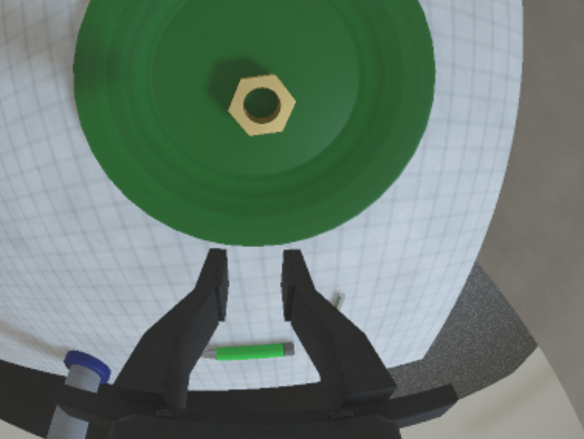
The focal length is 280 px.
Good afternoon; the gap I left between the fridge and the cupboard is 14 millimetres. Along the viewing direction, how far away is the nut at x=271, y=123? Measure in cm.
17.8
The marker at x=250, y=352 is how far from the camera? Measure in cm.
33.4
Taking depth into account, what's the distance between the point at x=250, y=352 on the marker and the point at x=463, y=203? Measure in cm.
31.4
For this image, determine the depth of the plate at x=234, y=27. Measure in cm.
15.6
